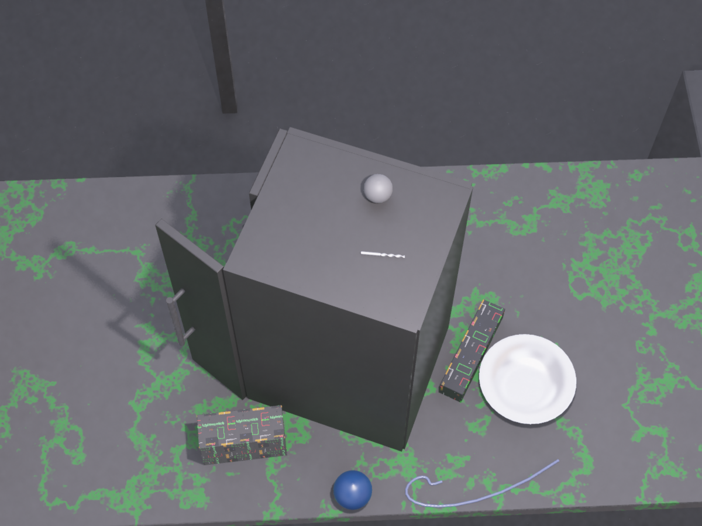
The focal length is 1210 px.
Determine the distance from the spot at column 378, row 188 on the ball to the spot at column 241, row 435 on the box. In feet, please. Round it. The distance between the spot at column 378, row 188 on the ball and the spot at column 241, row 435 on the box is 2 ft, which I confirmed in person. 2 ft
